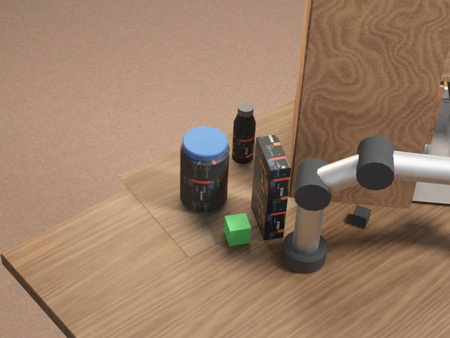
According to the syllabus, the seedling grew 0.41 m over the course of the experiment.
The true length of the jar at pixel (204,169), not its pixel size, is 0.16 m.
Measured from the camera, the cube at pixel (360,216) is 1.69 m away.
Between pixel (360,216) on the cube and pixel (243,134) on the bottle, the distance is 0.27 m.
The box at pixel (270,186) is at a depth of 1.59 m.
